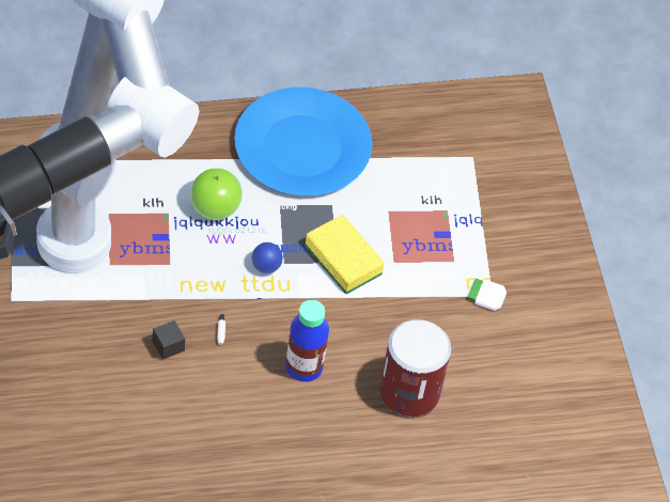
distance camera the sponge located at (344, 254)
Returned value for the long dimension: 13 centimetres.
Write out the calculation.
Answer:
Actual size = 13.0 cm, as given
Edge pixels: (321, 226), (368, 281)
Size in the image = sqrt((368 - 321)^2 + (281 - 226)^2) = 72 px
Focal length ≈ 2170 px
Distance from the camera = focal length * actual size / size in the image = 2170 * 13.0 / 72 = 391.8 cm
